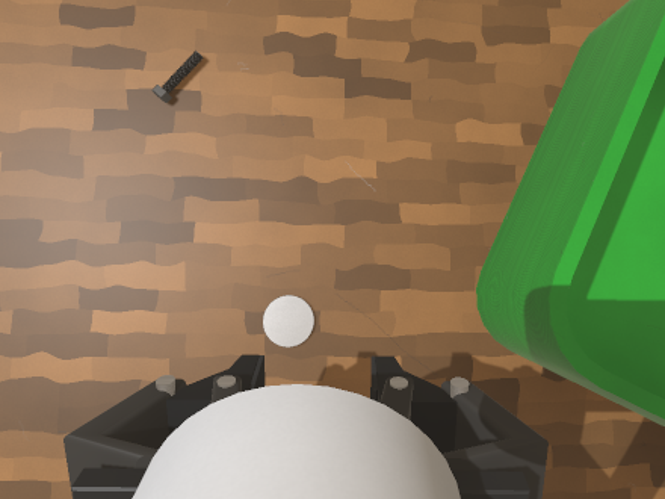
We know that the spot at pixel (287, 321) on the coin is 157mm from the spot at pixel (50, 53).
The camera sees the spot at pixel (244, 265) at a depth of 239mm.
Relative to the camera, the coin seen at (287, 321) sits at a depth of 237mm.
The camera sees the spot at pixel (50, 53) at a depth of 238mm.
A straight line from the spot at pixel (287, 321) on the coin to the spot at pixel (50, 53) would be 157mm long.
